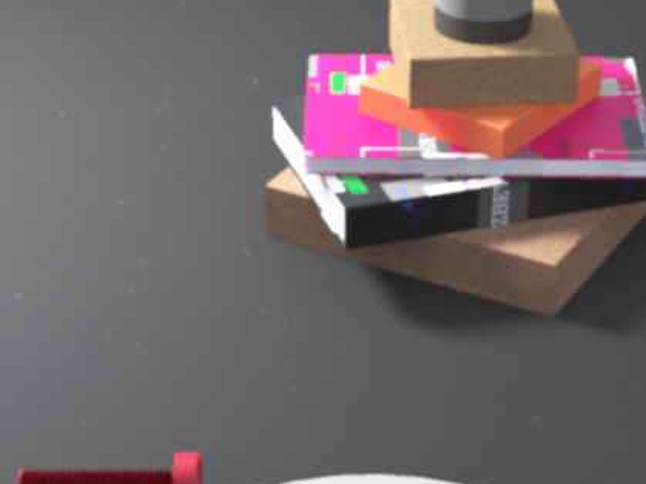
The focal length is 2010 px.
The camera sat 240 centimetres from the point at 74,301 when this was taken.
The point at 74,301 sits 240 centimetres from the camera.
